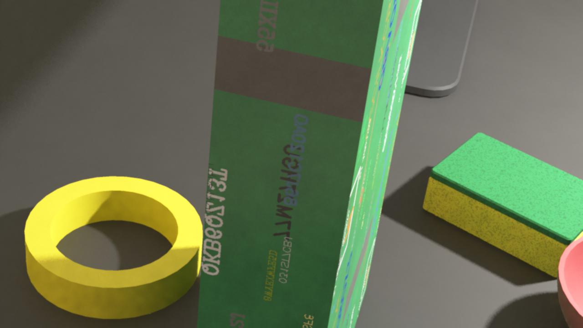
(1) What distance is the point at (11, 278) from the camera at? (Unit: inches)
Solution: 24.6 in
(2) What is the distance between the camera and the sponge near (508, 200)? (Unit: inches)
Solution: 26.9 in
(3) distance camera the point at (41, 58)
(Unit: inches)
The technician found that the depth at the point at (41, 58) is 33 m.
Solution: 33 m can't be right. It looks like about 32.7 in.
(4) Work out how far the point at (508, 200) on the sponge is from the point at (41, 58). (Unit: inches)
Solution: 15.1 in
